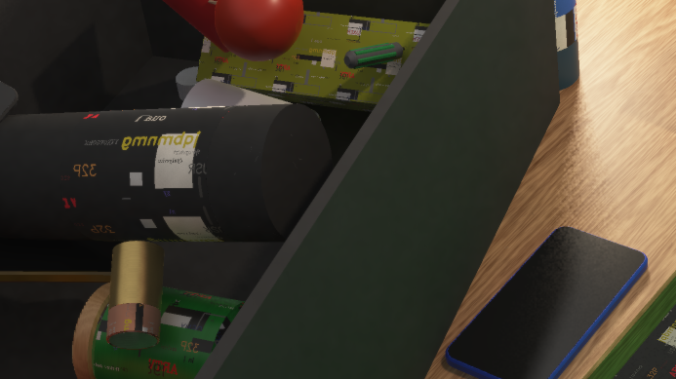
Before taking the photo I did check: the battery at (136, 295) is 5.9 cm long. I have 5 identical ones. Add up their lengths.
Going by the figure you gave, it's 29.5 cm.
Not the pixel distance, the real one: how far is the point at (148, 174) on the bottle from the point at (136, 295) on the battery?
I get 6.6 cm.
